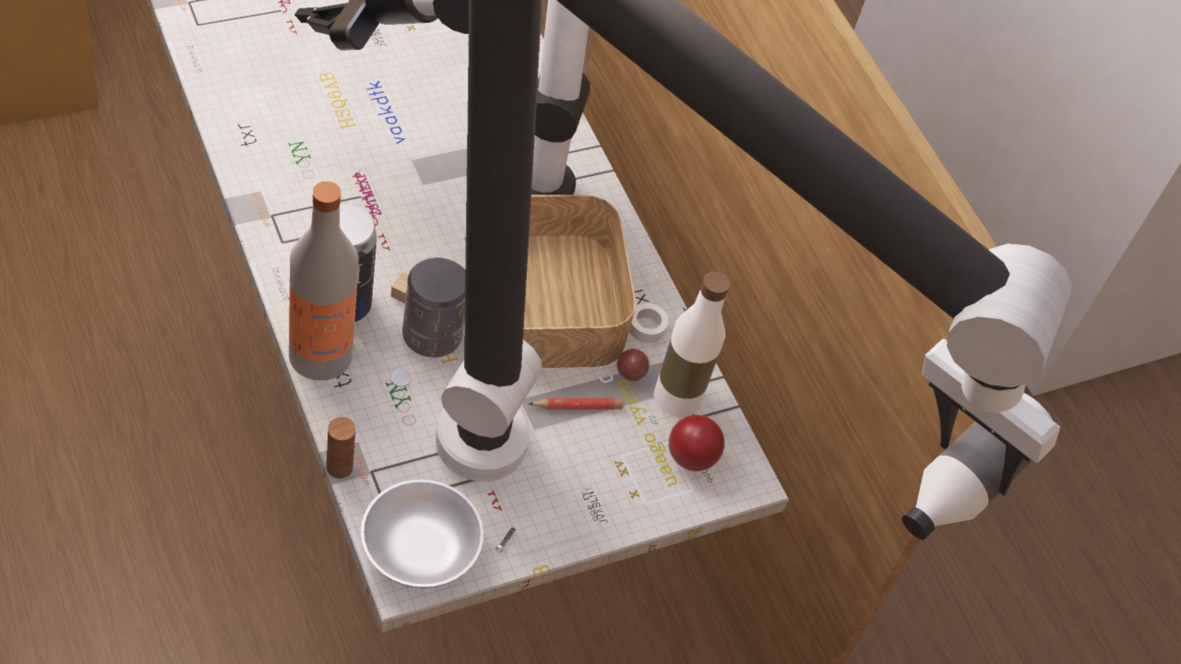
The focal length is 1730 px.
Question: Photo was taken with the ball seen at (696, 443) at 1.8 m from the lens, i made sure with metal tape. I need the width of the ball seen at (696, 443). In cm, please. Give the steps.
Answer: Depth ≈ 180.0 cm (as stated)
Opposite edges: (676, 423), (716, 462)
Apparent span = √((716 − 676)² + (462 − 423)²) = 56 px
Physical span = depth × apparent span ÷ focal length = 180.0 × 56 ÷ 1730 = 5.8 cm
